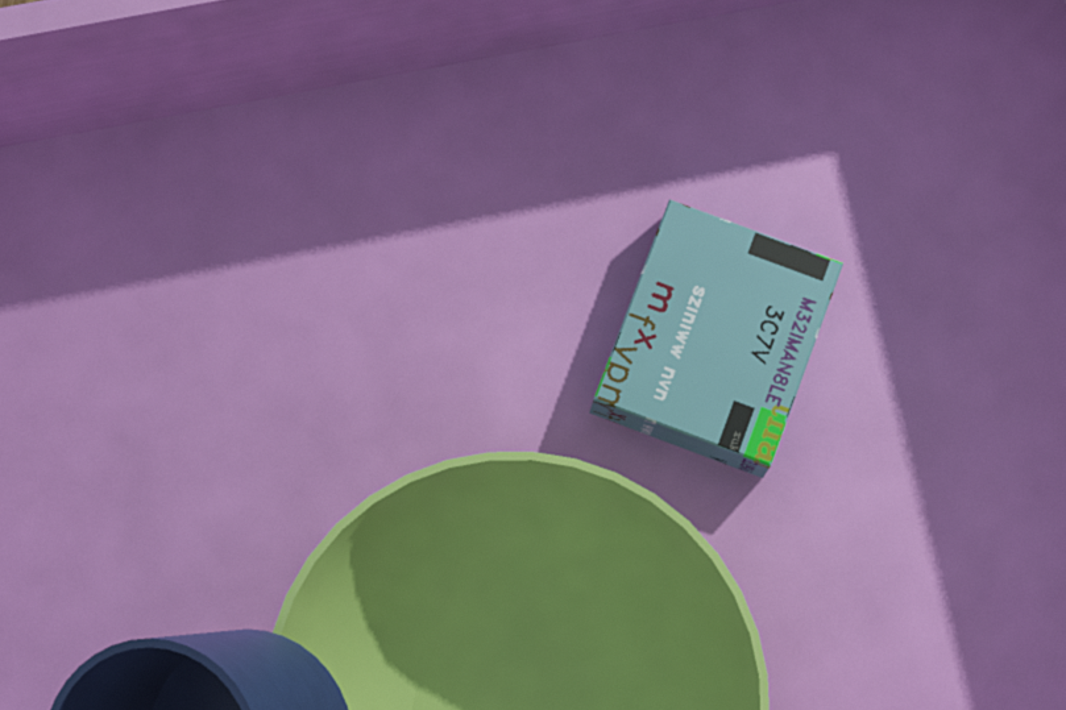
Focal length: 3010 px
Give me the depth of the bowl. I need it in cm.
112.9 centimeters.
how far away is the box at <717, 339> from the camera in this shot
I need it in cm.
About 114 centimeters.
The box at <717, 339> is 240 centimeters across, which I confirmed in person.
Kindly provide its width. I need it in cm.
That 240 centimeters doesn't fit this picture. I'd estimate 7 centimeters.
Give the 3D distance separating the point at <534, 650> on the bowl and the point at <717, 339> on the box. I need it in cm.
Somewhere around 13.7 centimeters.
